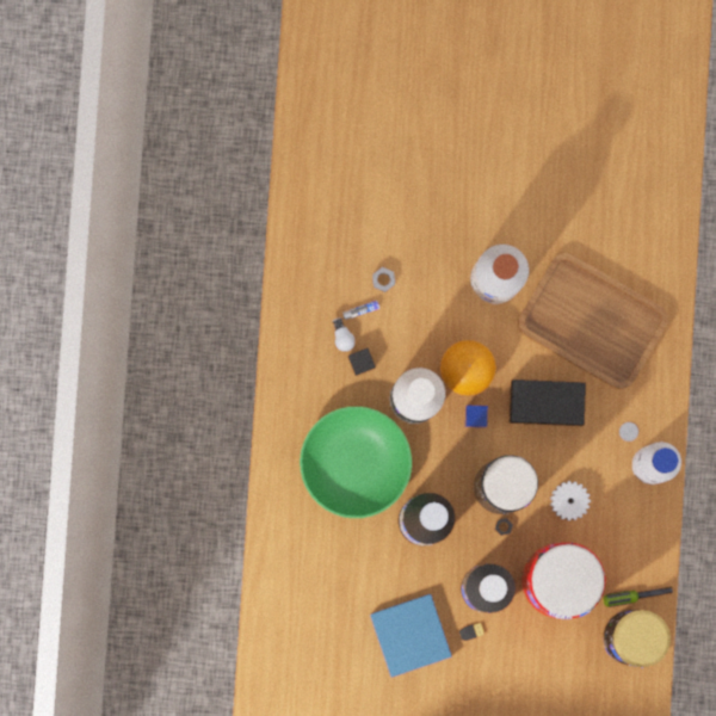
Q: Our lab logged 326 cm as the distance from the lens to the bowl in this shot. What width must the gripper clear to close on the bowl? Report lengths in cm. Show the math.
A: Distance from the camera ≈ 326.0 cm (as stated)
Opposite edges: (300, 463), (411, 463)
Size in the image = 411 - 300 = 111 px
Focal length ≈ 3260 px
Real size = distance from the camera * size in the image / focal length = 326.0 * 111 / 3260 = 11.1 cm
